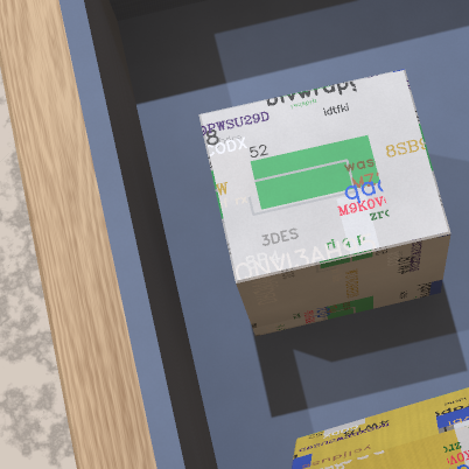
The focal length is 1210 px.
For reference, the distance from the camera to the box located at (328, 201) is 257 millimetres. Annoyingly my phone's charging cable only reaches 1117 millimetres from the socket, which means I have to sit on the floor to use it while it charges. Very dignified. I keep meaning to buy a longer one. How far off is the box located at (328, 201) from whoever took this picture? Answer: 257 millimetres
